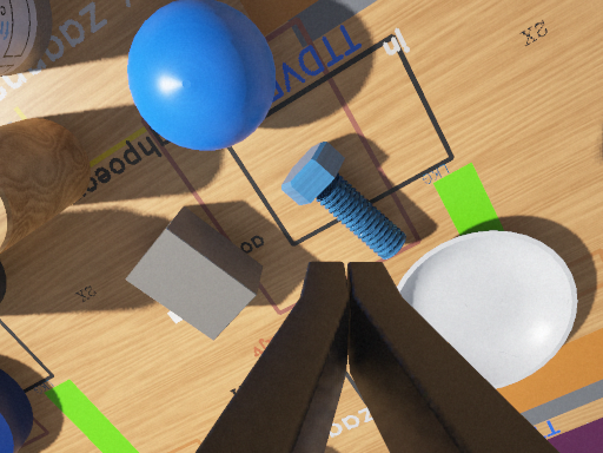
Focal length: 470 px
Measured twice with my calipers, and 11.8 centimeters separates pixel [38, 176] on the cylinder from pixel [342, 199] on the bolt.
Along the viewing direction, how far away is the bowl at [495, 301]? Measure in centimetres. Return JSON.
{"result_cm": 23.4}
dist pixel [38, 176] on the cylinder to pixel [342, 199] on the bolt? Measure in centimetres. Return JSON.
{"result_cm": 11.8}
